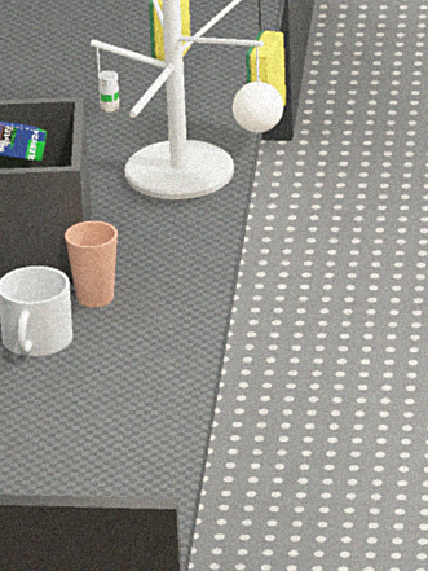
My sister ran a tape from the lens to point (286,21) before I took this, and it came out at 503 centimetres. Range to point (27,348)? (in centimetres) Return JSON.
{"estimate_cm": 359}
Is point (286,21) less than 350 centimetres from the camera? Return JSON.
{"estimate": false}
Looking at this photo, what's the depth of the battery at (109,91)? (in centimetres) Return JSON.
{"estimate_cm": 385}
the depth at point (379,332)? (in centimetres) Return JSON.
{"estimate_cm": 469}
